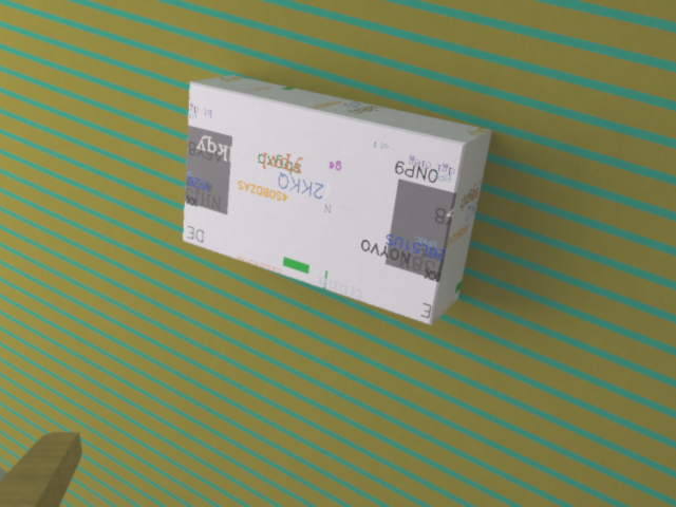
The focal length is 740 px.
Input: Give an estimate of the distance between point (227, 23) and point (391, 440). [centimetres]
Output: Around 19.8cm, point to point.
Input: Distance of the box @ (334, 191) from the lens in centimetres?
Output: Around 27.8cm.
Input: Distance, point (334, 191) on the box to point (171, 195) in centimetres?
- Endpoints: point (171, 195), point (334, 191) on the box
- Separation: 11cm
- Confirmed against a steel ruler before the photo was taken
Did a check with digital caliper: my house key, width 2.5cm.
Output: Using the given value, 11cm.
